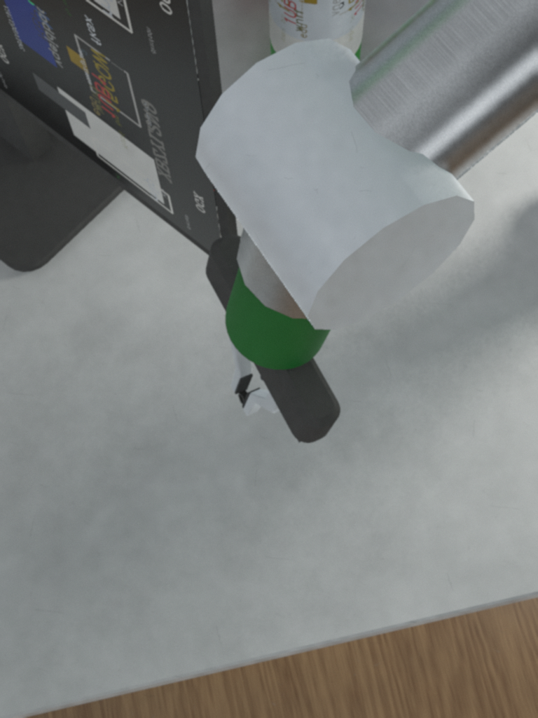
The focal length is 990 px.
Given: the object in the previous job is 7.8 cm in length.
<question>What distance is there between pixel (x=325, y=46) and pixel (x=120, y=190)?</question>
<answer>Around 49.8 cm</answer>
